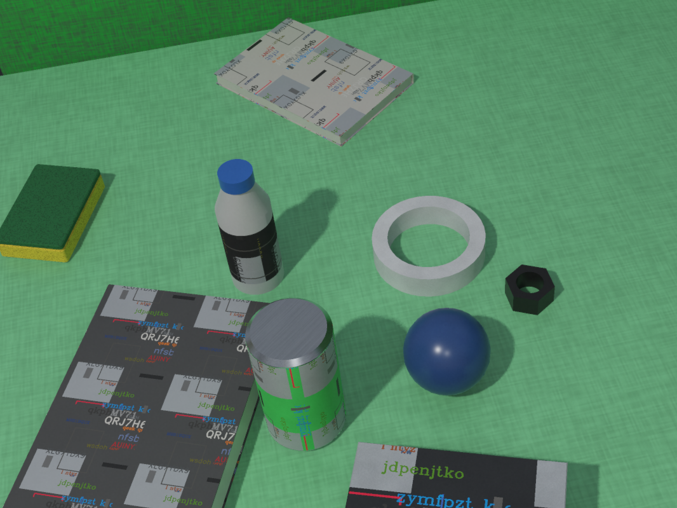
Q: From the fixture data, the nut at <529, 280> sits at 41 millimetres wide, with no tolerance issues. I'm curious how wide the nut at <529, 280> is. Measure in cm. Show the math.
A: Physical size = 4.1 cm (your figure)
Answer: 4.1 cm
